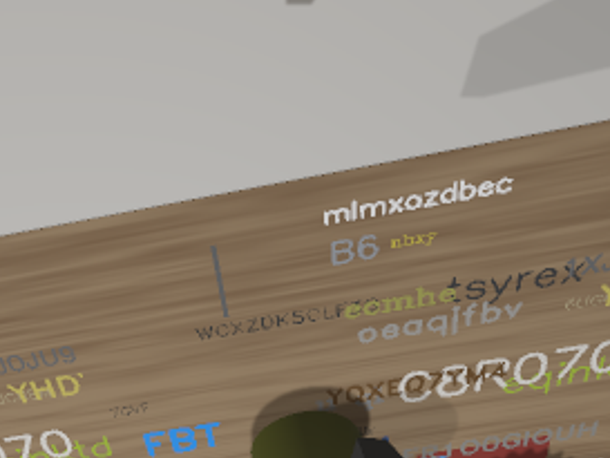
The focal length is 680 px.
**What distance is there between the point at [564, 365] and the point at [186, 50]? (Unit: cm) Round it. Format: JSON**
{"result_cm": 16}

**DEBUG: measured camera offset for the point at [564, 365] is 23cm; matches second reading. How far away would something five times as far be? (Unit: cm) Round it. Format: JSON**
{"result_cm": 115}

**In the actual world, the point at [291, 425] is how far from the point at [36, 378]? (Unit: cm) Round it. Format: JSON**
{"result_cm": 8}

